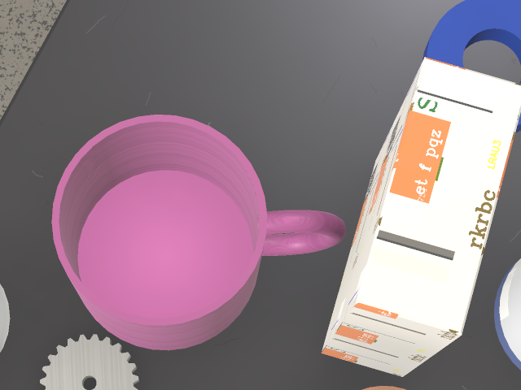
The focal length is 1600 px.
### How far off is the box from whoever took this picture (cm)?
58 centimetres

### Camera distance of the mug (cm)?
76 centimetres

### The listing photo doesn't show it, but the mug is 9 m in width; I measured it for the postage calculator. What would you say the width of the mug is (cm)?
It looks closer to 9 centimetres, so I'd double-check that 9 m.

